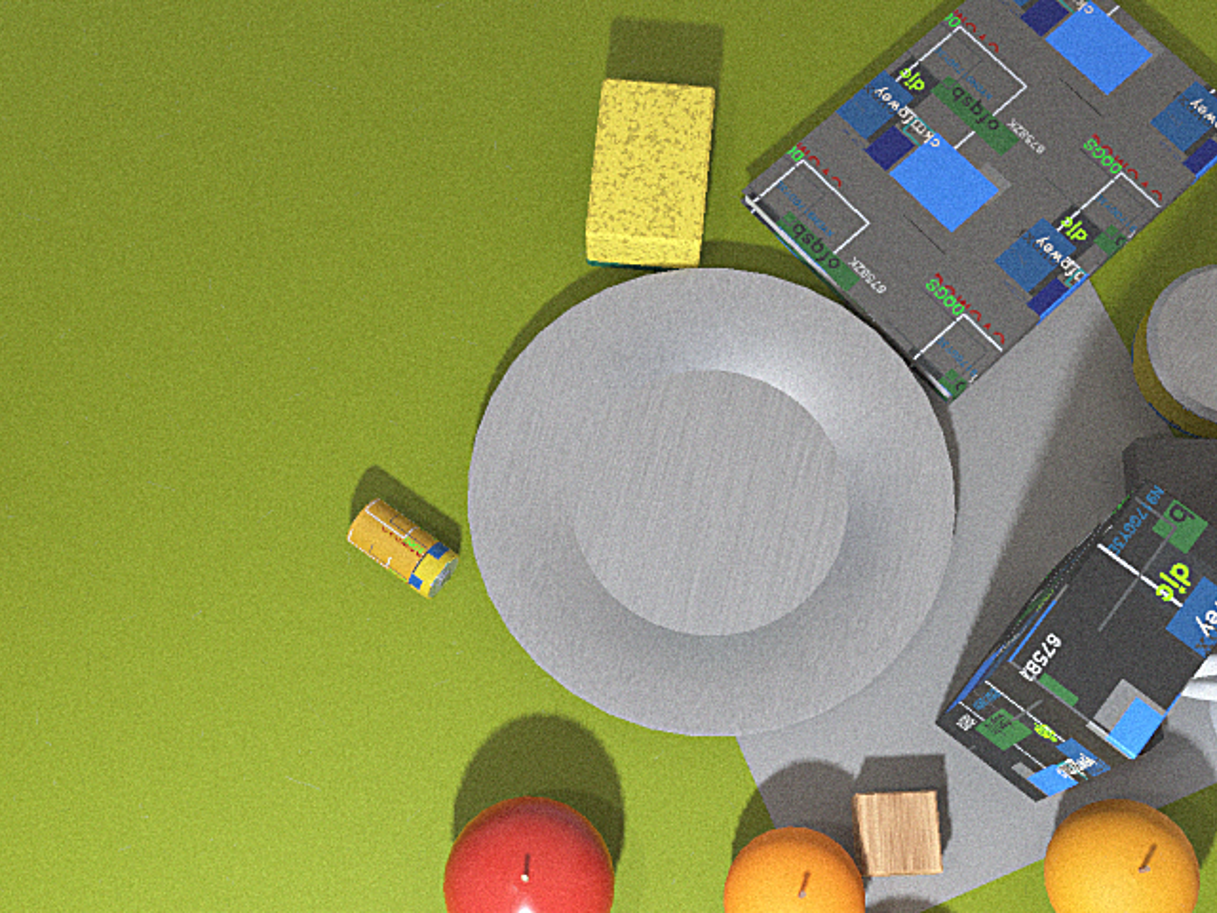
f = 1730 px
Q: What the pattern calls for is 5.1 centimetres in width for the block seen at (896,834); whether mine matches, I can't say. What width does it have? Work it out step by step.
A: Distance from the camera ~ 79.1 cm
Edge pixels: (855, 837), (938, 830)
Size in the image = sqrt((938 - 855)**2 + (837 - 830)**2) = 83 px
Actual size = distance from the camera * size in the image / focal length = 79.1 * 83 / 1730 = 3.8 cm
